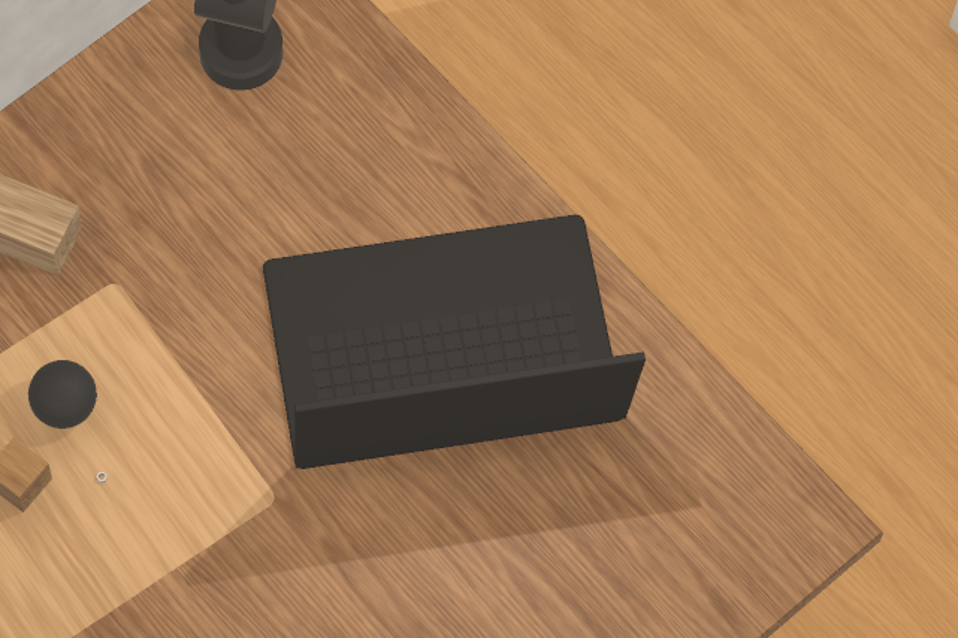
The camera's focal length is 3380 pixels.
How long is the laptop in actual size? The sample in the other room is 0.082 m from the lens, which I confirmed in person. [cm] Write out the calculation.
Distance from the camera ≈ 333.6 cm
Edge pixels: (278, 365), (602, 316)
Span in pixels = √((602 - 278)² + (365 - 316)²) = 328 px
True span = distance from the camera × span in pixels / focal length = 333.6 × 328 / 3380 = 32.4 cm
